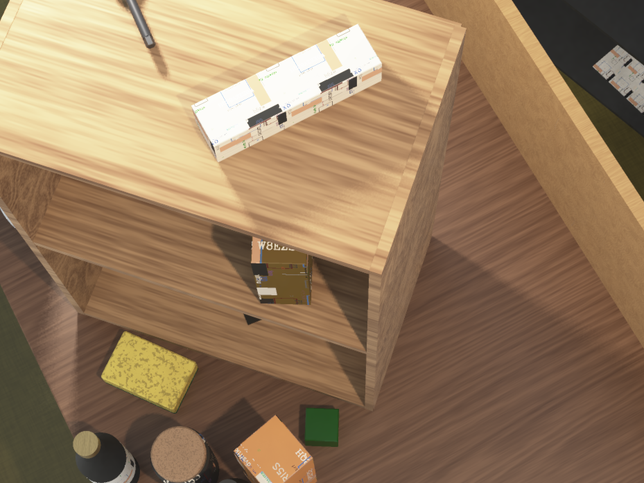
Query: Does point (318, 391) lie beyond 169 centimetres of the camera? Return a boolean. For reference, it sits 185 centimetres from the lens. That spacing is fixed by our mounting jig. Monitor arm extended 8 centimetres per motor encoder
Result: True
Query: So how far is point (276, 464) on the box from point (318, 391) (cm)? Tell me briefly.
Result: It comes to 23 centimetres.
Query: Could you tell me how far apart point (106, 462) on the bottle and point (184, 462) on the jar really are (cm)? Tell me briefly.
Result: 10 centimetres
